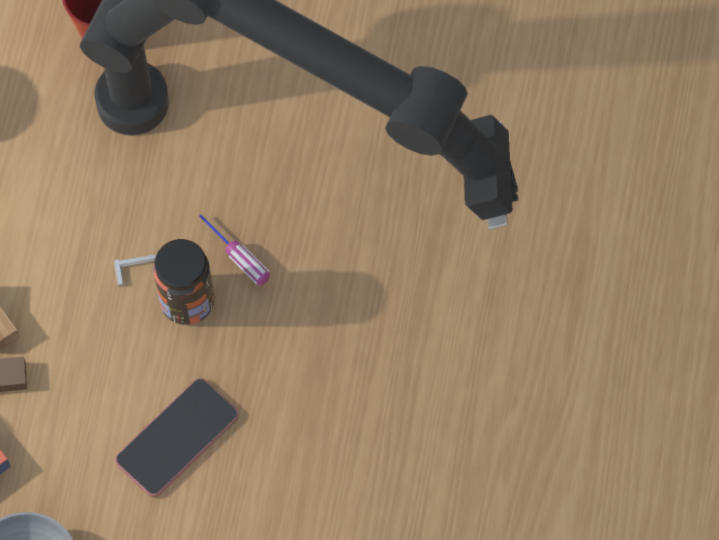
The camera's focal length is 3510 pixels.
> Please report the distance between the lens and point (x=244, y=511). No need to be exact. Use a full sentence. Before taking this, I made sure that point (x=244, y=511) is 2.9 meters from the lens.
Relative to the camera, point (x=244, y=511) sits at a depth of 2.9 meters.
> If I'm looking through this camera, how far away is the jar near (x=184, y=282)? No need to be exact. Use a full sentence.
Along the camera's viewing axis, the jar near (x=184, y=282) is 2.9 meters out.
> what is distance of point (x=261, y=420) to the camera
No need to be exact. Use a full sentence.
The range from the camera to point (x=261, y=420) is 2.9 meters.
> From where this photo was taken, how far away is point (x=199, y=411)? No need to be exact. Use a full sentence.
The range from the camera to point (x=199, y=411) is 2.9 meters.
